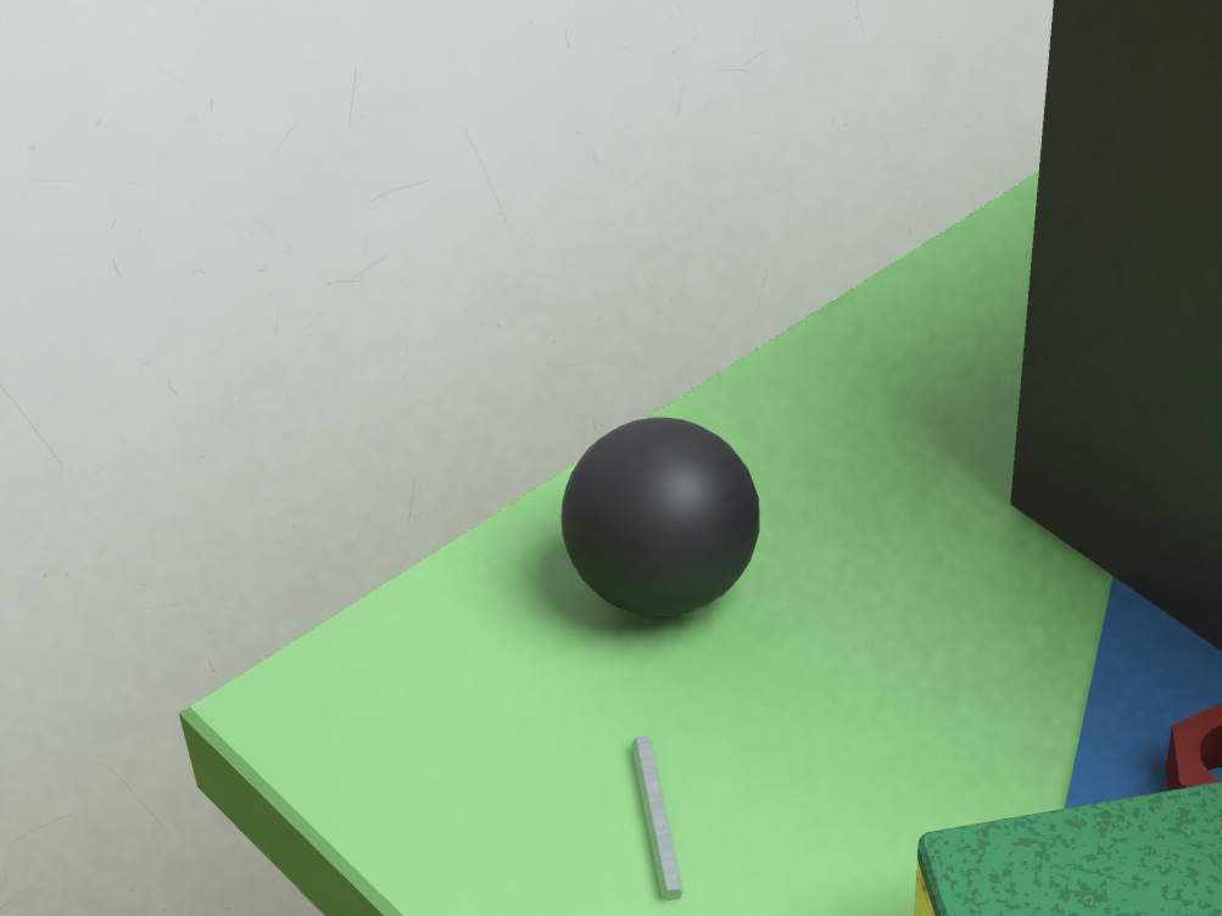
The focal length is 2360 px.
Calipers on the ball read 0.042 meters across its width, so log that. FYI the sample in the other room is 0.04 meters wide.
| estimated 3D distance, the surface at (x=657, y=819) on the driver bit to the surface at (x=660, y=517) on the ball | 0.062 meters |
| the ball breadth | 0.042 meters |
